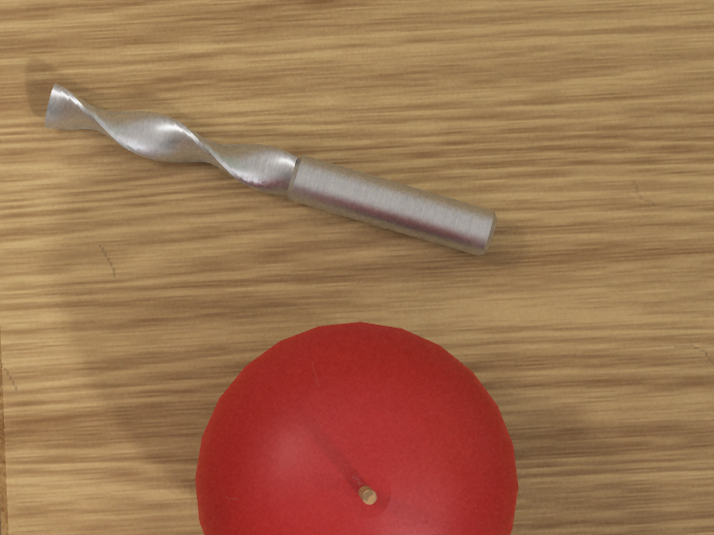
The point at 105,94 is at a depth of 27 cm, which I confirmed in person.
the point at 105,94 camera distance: 27 cm
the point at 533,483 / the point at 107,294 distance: 9 cm
